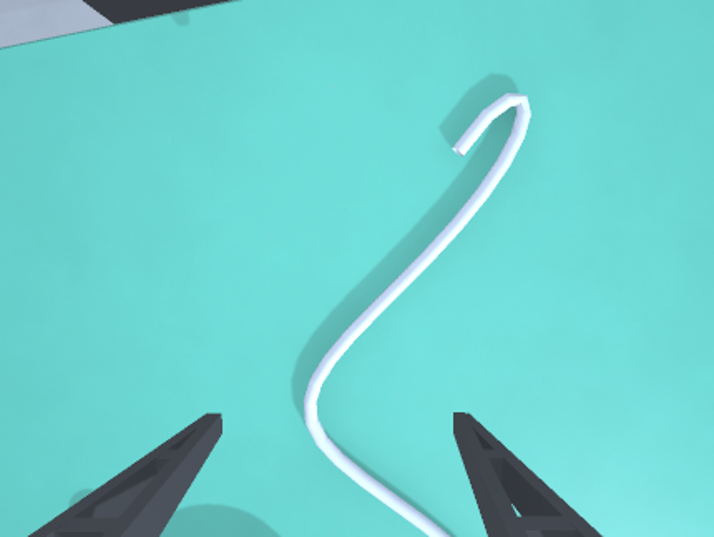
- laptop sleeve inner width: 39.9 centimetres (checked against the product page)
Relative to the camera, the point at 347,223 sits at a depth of 18.9 centimetres.
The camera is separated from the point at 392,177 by 18.5 centimetres.
